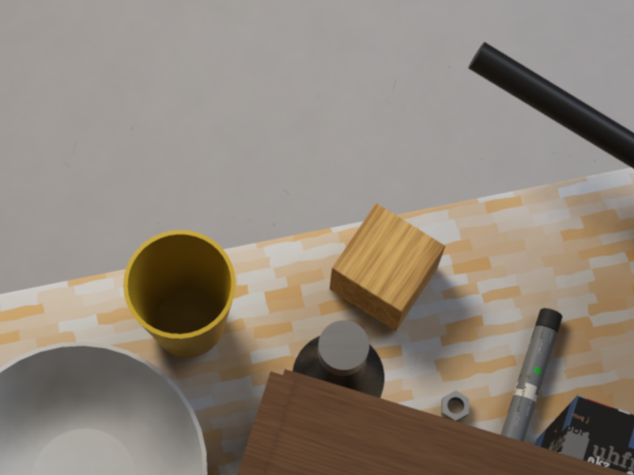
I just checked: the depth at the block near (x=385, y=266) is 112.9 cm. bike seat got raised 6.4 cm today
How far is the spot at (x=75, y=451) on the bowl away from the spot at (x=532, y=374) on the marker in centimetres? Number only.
33.4
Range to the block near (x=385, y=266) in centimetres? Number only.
112.9
